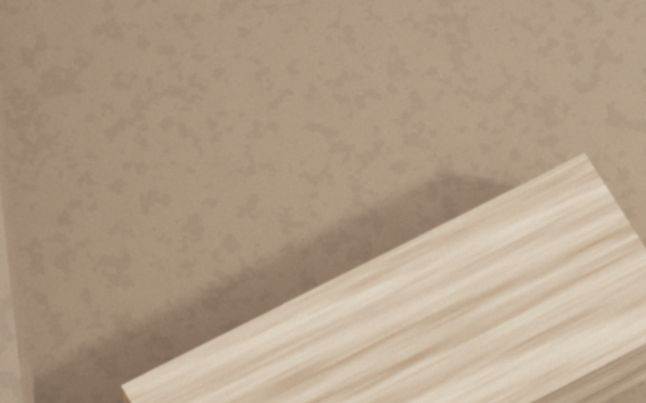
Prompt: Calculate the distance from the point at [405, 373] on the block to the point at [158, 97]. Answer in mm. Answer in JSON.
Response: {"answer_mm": 83}

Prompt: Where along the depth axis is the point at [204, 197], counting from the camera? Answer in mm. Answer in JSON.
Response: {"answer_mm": 699}

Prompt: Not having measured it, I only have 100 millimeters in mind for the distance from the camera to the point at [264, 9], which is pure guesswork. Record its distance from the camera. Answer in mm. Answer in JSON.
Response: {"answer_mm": 716}

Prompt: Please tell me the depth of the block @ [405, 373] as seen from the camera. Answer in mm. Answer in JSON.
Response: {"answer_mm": 663}

